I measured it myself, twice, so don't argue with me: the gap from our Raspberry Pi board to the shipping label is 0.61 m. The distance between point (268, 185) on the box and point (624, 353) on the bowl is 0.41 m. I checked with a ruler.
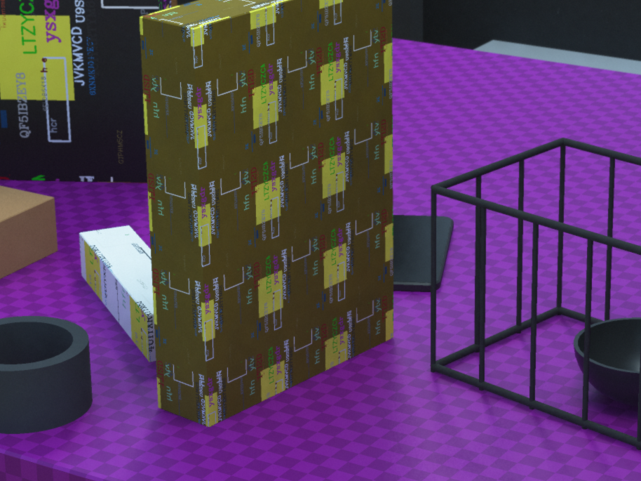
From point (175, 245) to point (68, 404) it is 0.19 m.
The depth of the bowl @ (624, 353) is 2.13 m.
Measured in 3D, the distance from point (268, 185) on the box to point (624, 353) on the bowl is 0.41 m.
